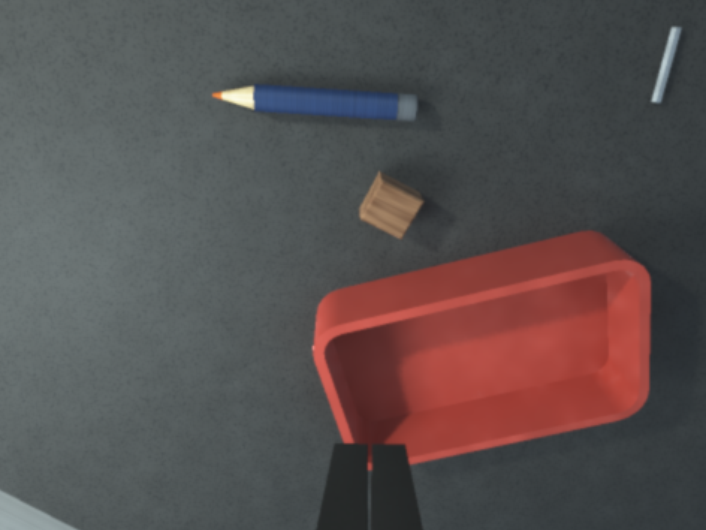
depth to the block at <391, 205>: 31.6cm.
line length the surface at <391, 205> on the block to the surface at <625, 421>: 28.7cm.
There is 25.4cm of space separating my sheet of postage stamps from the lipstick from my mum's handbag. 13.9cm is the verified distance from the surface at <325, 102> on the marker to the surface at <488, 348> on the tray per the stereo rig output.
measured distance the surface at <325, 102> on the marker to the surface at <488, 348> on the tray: 13.9cm.
